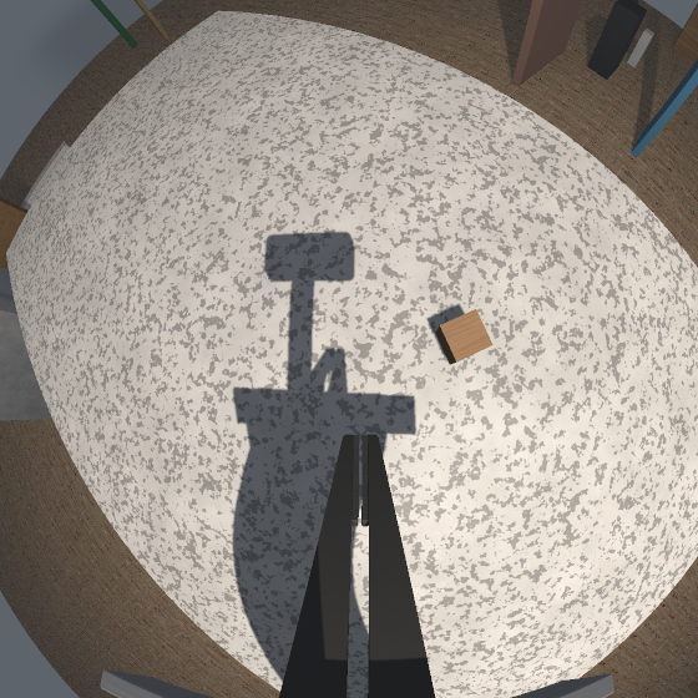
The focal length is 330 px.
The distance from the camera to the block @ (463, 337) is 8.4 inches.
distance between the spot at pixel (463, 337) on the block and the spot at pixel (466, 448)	3.5 inches
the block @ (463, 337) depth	8.4 inches
